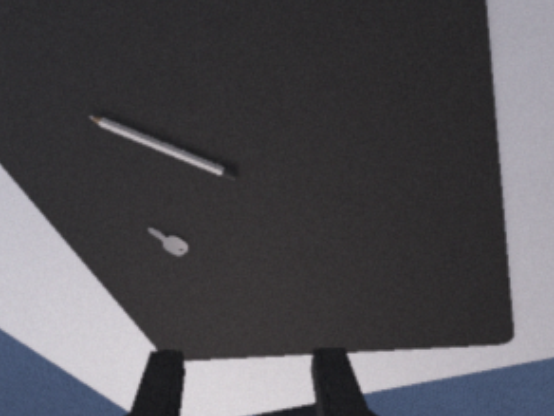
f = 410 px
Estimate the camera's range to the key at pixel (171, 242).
Around 41.3cm.
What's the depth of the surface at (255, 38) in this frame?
Around 27.6cm.
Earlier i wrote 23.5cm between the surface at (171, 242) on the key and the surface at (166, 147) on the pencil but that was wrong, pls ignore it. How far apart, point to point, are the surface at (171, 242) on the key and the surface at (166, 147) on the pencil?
Around 11.7cm.
